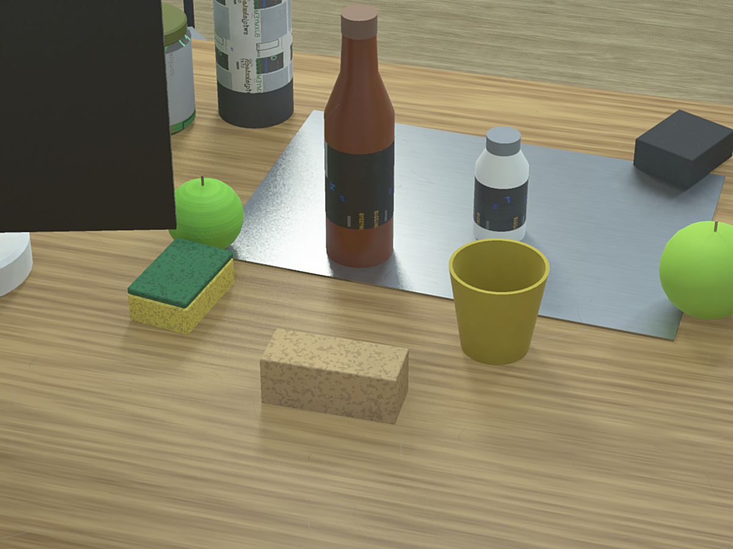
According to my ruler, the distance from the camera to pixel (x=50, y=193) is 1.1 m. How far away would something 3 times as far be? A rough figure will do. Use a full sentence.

It works out to 3.3 m.

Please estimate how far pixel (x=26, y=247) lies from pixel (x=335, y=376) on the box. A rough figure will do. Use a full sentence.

Measured point to point, pixel (x=335, y=376) on the box and pixel (x=26, y=247) are 0.3 m apart.

